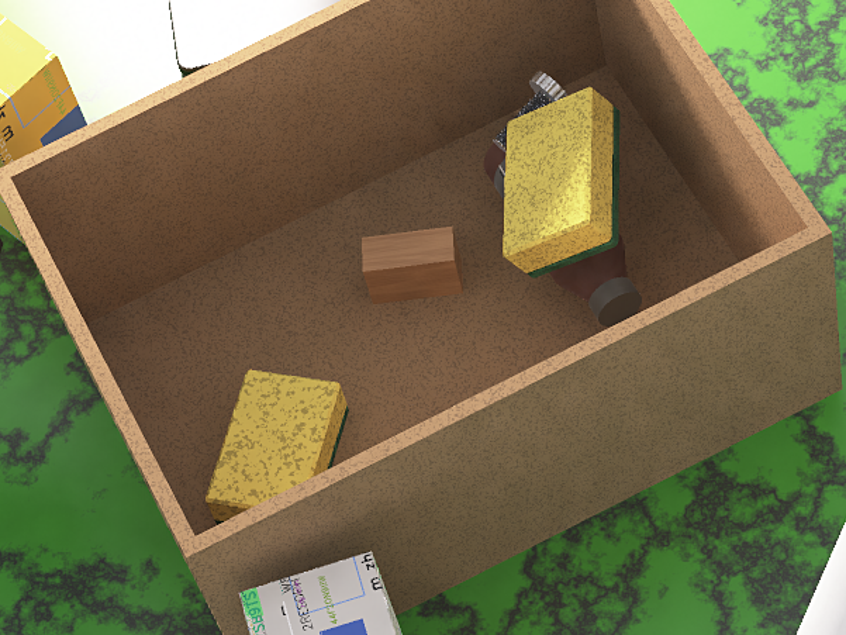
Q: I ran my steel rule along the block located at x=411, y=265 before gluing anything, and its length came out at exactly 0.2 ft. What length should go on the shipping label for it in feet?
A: 0.2 ft
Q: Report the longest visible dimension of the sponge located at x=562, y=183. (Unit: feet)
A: Around 0.3 ft
